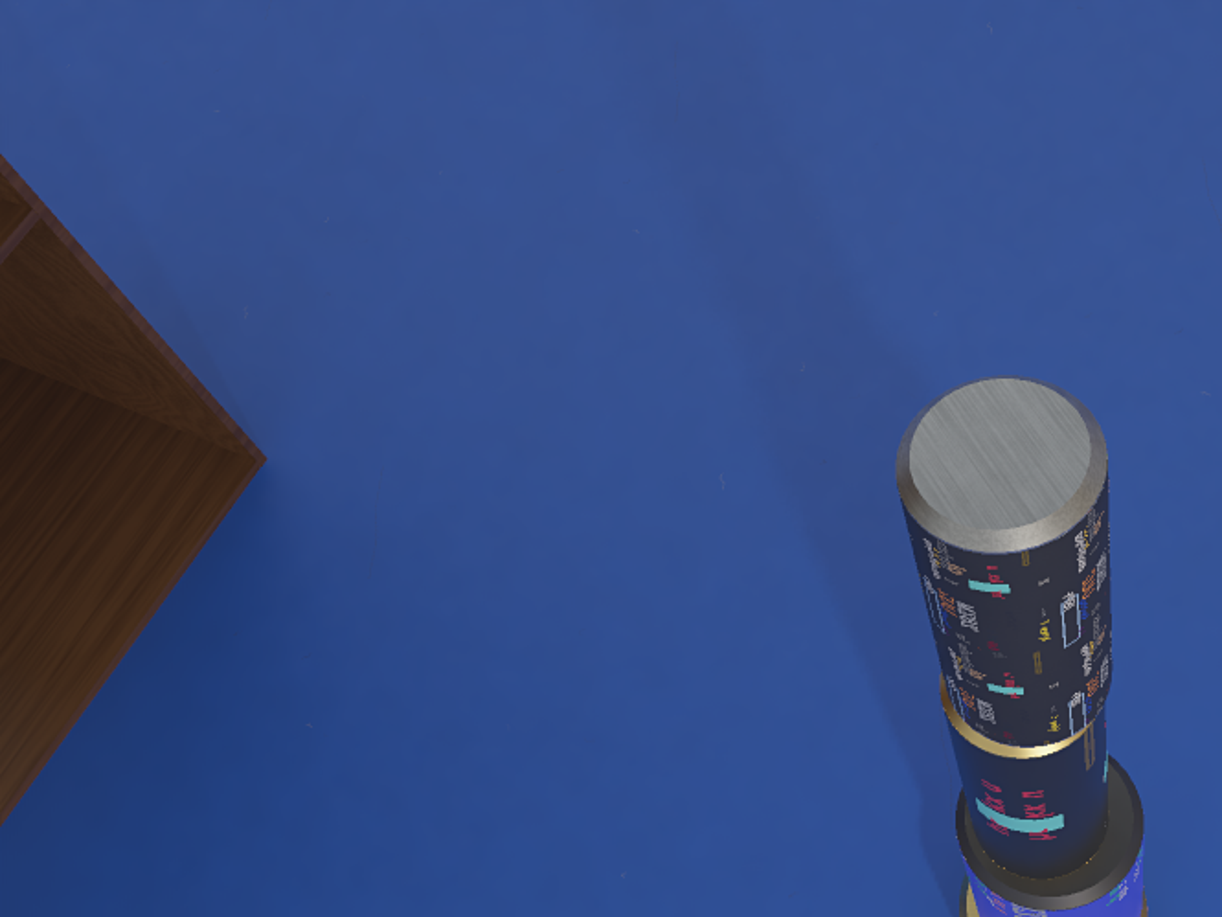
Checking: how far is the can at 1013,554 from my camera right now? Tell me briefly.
Measured from the camera, the can at 1013,554 is 37.9cm away.
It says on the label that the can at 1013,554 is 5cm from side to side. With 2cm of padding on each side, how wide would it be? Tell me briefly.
It works out to 9cm.
